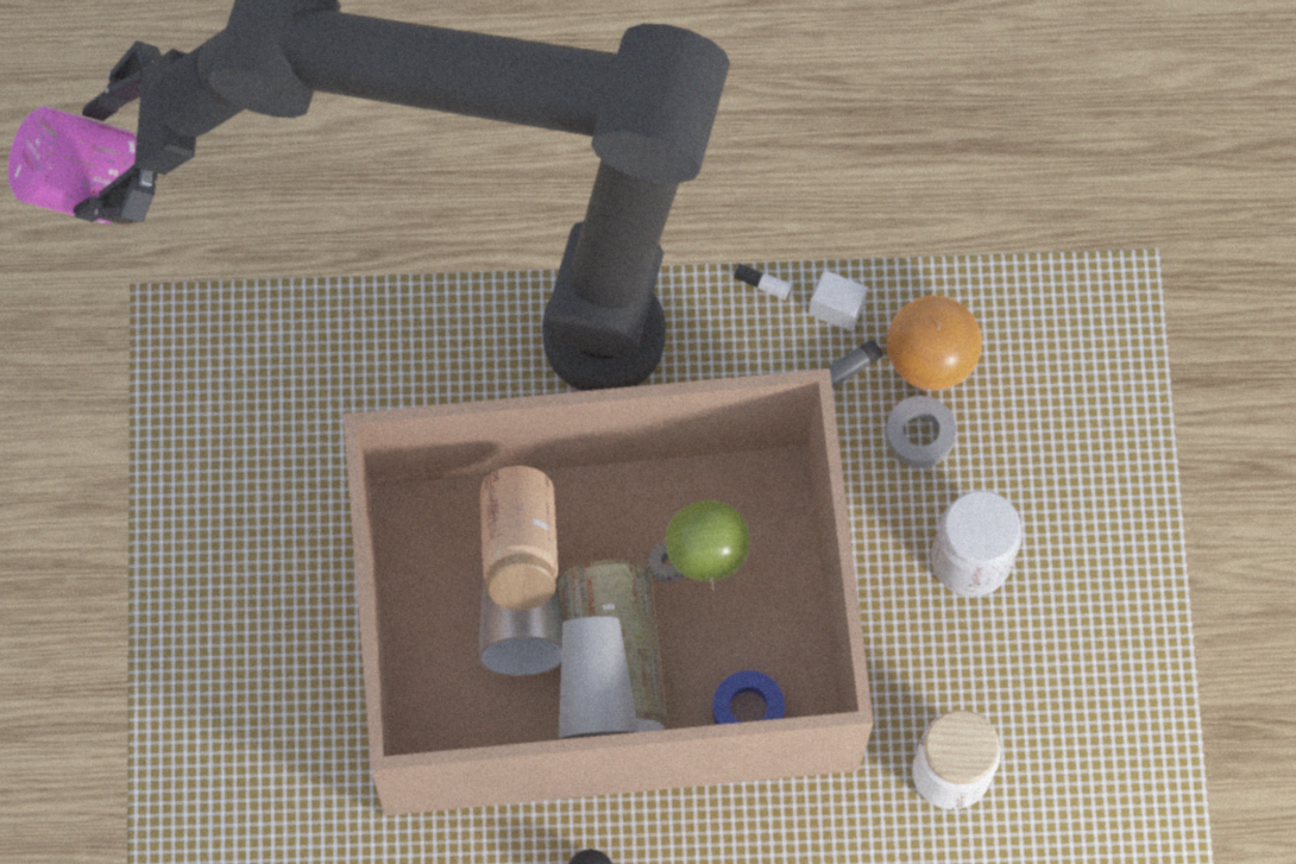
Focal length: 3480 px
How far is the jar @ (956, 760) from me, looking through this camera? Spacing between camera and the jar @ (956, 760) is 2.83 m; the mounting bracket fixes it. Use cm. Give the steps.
Depth ≈ 283.0 cm (as stated)
So the depth is 283.0 cm.
